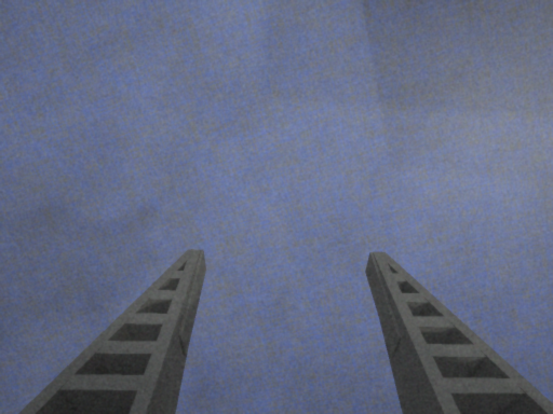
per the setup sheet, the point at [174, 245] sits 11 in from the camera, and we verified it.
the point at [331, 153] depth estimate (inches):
10
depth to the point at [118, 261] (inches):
11.3
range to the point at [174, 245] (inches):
11
